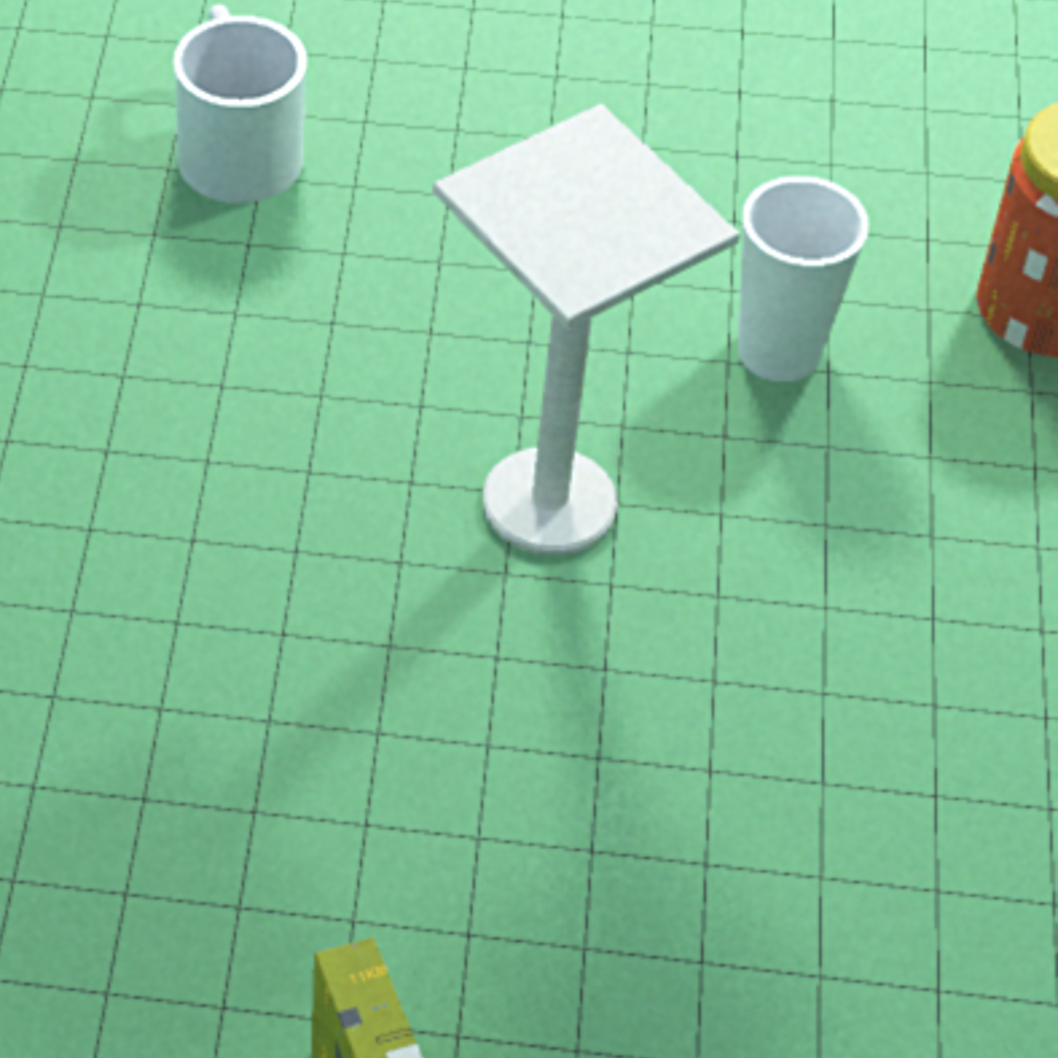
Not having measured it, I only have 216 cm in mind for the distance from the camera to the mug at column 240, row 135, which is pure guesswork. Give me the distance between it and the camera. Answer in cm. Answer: around 169 cm
